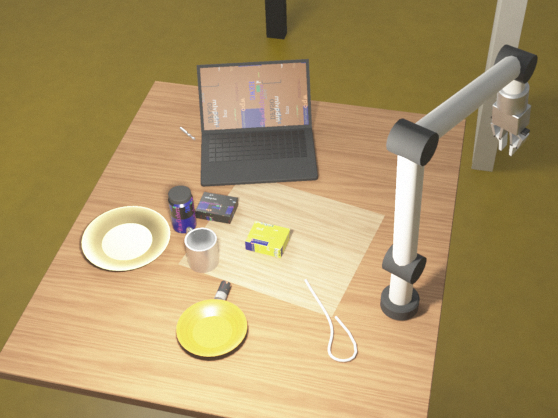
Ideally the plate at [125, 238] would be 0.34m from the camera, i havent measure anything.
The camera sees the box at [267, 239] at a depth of 2m.
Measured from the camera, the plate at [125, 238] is 2.05m away.
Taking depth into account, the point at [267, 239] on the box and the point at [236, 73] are 0.54m apart.
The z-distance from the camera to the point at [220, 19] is 4.46m.
